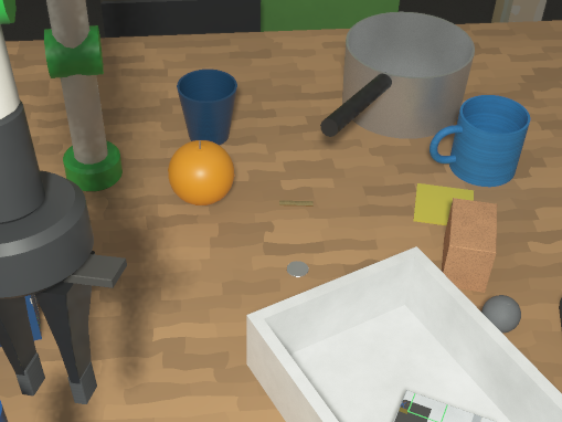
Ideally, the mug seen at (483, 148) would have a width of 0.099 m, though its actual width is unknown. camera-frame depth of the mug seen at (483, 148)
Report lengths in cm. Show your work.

Real size: about 9.5 cm
Edge pixels: (447, 127), (521, 151)
Size in pixels = sqrt((521 - 447)^2 + (151 - 127)^2) = 78 px
Focal length: about 840 px
Distance from the camera = focal length * real size / size in pixels = 840 * 9.5 / 78 = 102.3 cm
